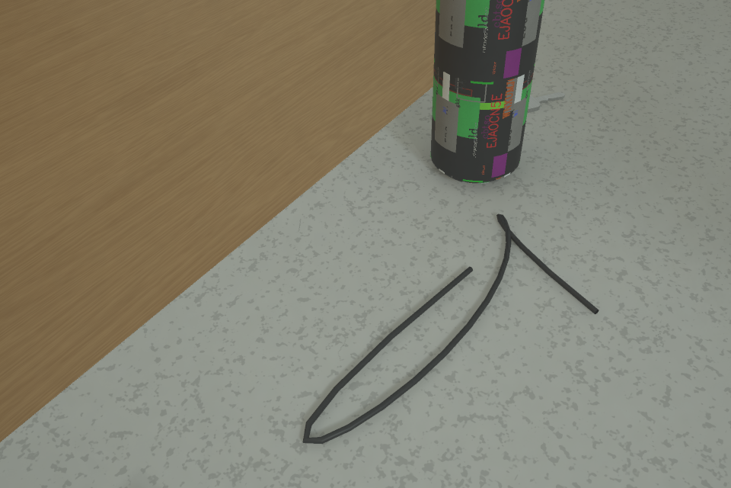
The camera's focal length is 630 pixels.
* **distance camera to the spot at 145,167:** 195.9 centimeters.
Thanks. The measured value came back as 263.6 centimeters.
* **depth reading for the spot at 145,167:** 263.6 centimeters.
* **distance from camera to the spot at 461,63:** 49.2 centimeters.
